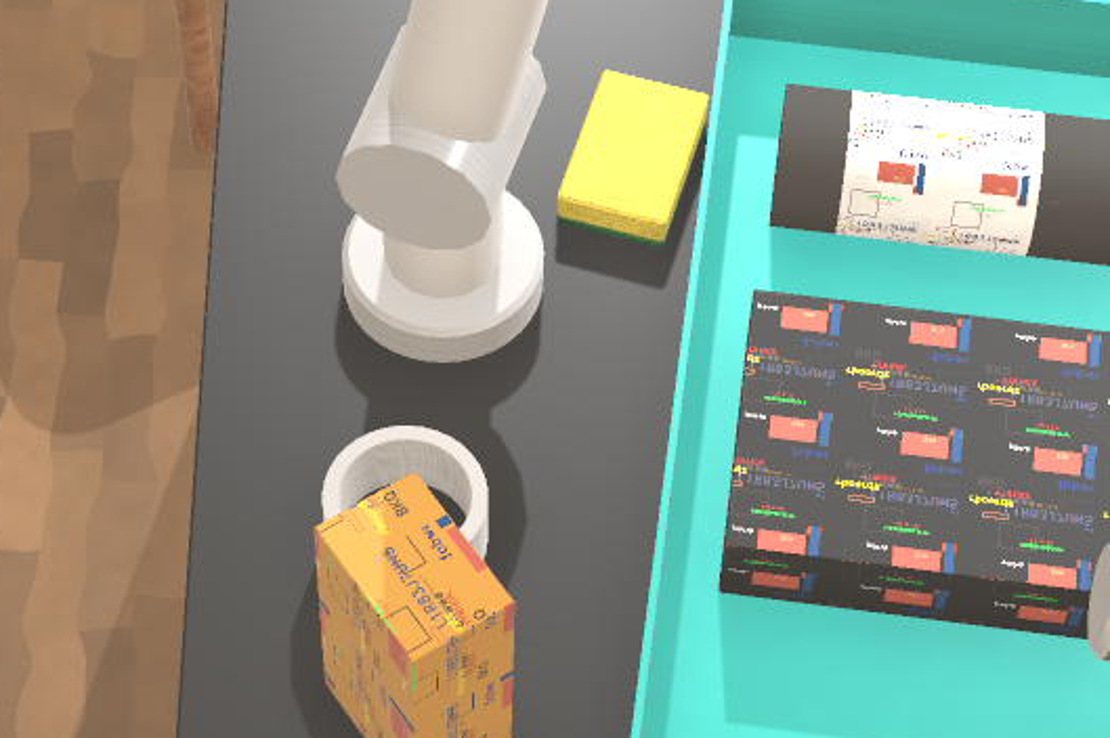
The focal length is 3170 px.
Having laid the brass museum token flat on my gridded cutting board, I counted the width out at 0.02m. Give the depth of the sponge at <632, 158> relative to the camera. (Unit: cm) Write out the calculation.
Actual span ~ 6.9 cm
Edges: (581, 140), (686, 176)
Apparent span = sqrt((686 - 581)**2 + (176 - 140)**2) = 111 px
Depth = focal length * actual span / apparent span = 3170 * 6.9 / 111 = 197.1 cm
